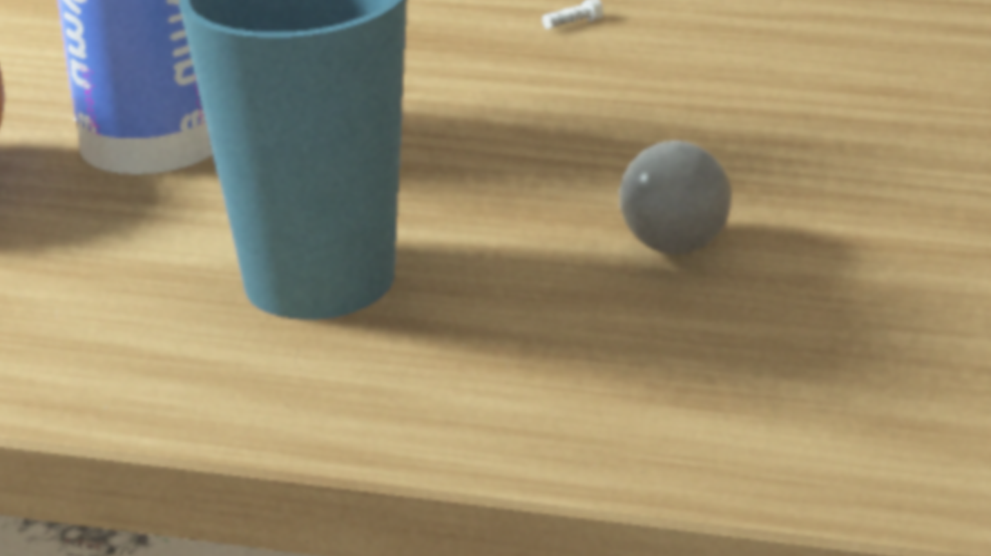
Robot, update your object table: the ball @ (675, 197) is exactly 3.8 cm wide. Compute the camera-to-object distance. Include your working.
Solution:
Real span ≈ 3.8 cm, as given
Endpoints: (621, 197), (730, 197)
Apparent span = 730 - 621 = 109 px
Focal length ≈ 2090 px
Distance = focal length × real span / apparent span = 2090 × 3.8 / 109 = 72.9 cm
